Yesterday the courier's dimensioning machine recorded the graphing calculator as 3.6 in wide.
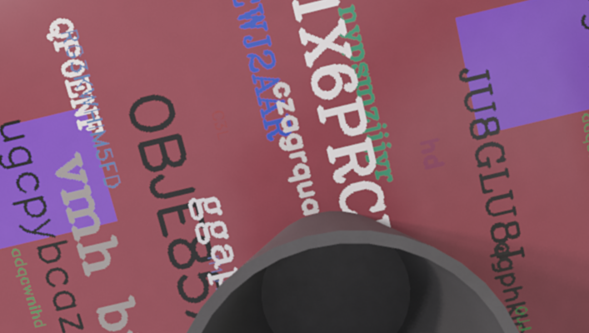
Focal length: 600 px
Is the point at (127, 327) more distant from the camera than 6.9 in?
Yes.
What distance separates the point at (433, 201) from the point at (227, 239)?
About 3 in.
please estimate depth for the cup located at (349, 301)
About 8.4 in.
